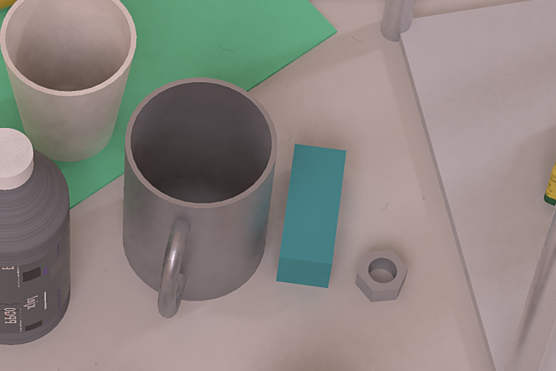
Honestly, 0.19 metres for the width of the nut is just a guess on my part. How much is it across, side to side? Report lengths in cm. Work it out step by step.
Distance ≈ 153.3 cm
Edges: (360, 266), (402, 285)
Apparent span = √((402 - 360)² + (285 - 266)²) = 46 px
Focal length ≈ 2680 px
True span = distance · apparent span / focal length = 153.3 · 46 / 2680 = 2.6 cm
